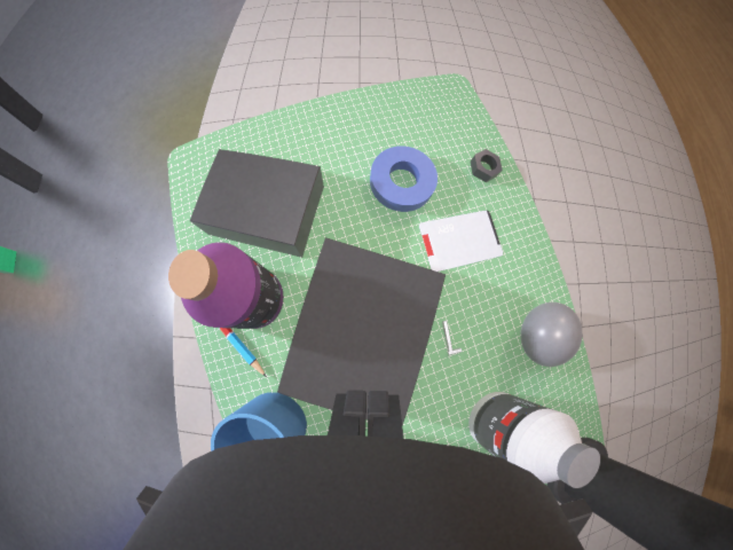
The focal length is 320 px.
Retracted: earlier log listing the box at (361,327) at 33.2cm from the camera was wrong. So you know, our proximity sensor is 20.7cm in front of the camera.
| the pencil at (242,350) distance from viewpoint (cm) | 29.4 |
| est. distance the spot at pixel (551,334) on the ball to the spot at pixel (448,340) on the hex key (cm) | 10.2 |
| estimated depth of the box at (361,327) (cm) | 26.2 |
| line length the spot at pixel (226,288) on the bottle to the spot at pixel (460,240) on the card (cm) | 24 |
